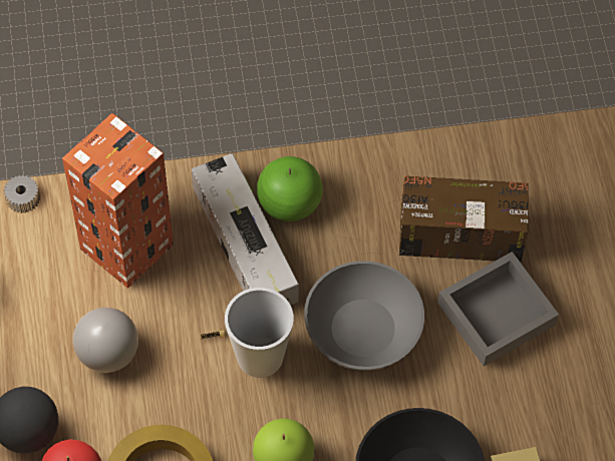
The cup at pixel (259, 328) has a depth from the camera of 1.99 meters.
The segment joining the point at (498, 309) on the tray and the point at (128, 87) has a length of 1 meter.
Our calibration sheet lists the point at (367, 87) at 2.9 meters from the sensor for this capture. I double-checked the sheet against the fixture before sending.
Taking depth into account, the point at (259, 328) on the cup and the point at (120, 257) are 0.16 meters apart.
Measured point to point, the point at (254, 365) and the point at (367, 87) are 1 meter apart.
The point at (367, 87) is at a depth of 2.9 meters.
